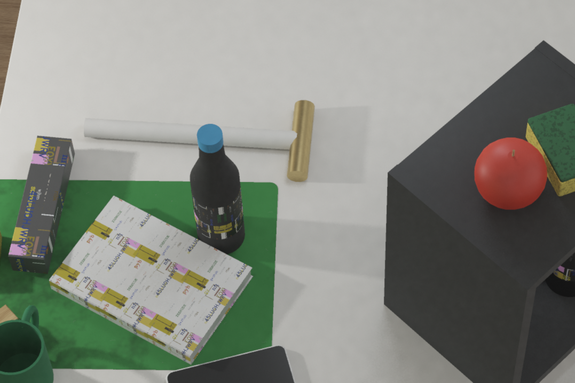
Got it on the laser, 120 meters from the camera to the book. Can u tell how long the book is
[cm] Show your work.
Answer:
120 meters can't be right, so I'll go by the picture.
Distance ~ 235.1 cm
Edges: (80, 239), (224, 317)
Span in the image = sqrt((224 - 80)**2 + (317 - 239)**2) = 164 px
Focal length ~ 1900 px
True span = distance * span in the image / focal length = 235.1 * 164 / 1900 = 20.3 cm
